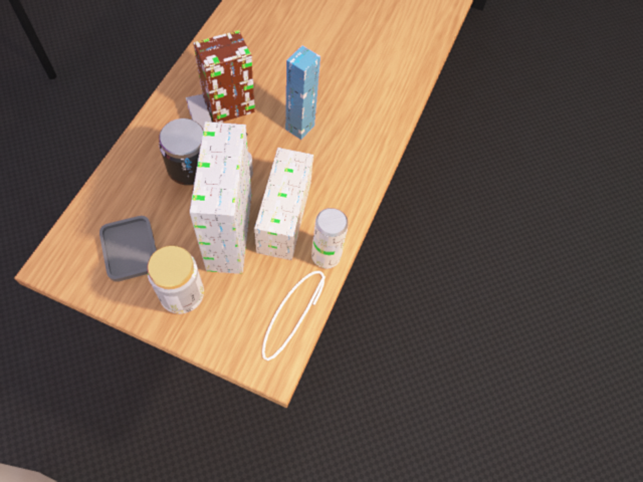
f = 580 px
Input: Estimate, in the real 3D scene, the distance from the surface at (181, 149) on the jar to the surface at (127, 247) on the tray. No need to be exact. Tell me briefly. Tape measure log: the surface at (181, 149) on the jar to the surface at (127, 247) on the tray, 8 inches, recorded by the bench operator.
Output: Using the given value, 8 inches.
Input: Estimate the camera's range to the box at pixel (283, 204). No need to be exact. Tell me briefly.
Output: 39 inches from the camera.
